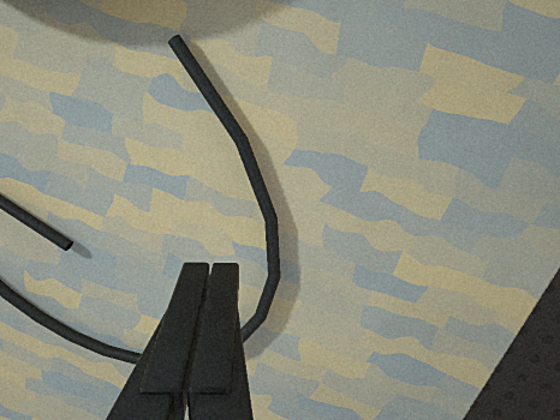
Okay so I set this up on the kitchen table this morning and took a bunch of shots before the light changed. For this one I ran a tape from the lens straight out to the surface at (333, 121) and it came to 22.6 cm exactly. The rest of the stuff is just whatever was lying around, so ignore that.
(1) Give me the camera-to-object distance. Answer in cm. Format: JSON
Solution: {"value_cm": 22.6}
